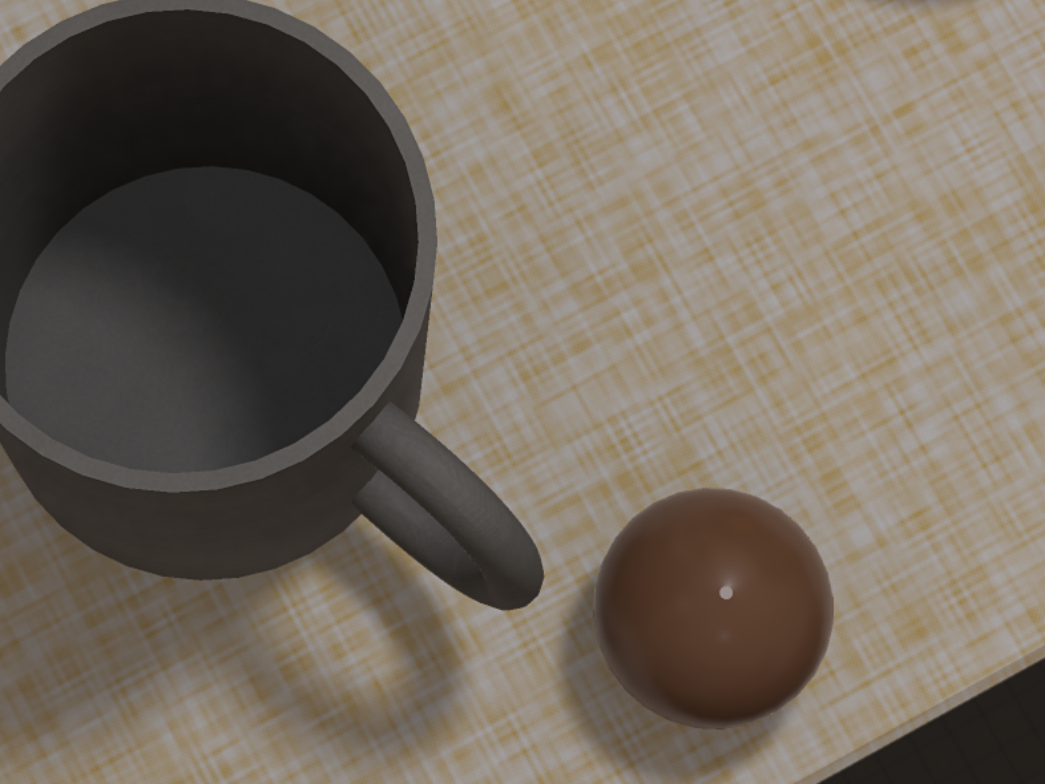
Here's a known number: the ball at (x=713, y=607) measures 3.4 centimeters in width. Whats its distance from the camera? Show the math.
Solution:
Actual size ≈ 3.4 cm (as stated)
Endpoints: (621, 530), (804, 686)
Size in pixels = √((804 − 621)² + (686 − 530)²) = 240 px
Focal length ≈ 3340 px
Depth = focal length × actual size / size in pixels = 3340 × 3.4 / 240 = 47.3 cm
